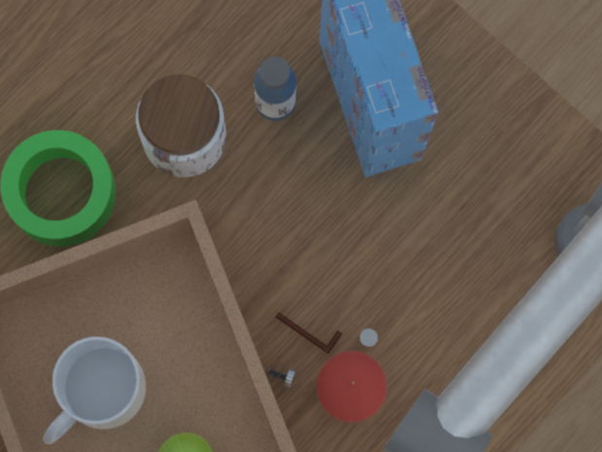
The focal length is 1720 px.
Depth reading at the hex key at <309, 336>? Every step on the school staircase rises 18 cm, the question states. about 177 cm
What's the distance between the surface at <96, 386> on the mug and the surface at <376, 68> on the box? about 44 cm
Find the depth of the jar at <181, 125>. about 170 cm
